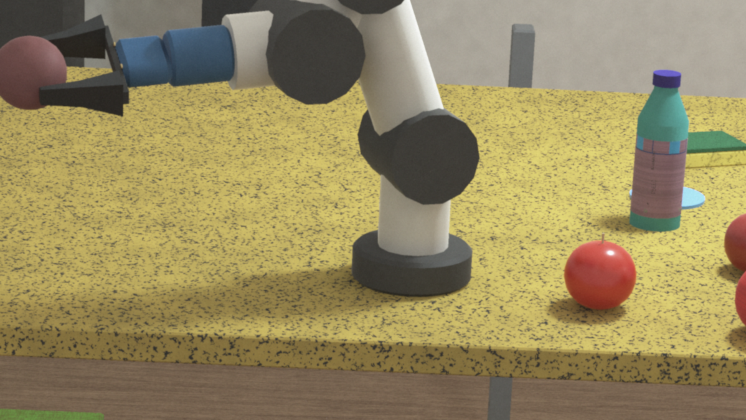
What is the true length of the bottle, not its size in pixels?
It measures roughly 0.6 feet.
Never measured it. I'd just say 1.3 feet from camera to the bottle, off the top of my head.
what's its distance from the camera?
It's 7.5 feet away.
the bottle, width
Around 0.2 feet, I'd say.
